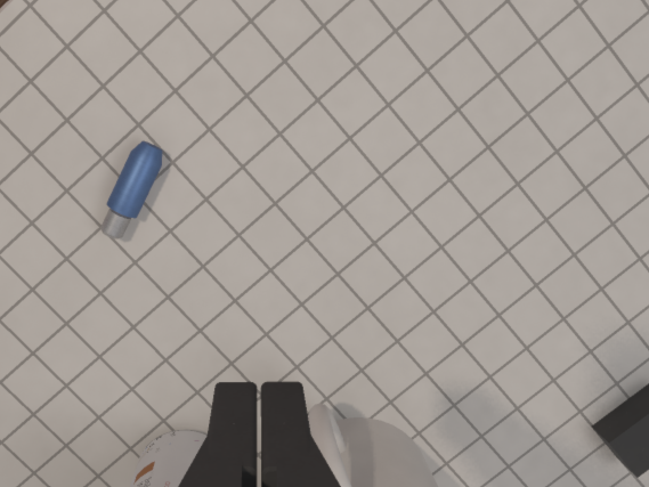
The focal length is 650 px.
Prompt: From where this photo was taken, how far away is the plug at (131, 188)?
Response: Around 30.5 centimeters

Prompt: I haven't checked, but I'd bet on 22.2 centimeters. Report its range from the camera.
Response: Around 30.5 centimeters

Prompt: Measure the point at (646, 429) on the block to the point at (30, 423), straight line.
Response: Around 32.7 centimeters

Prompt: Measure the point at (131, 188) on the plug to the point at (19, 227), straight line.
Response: Around 6.6 centimeters

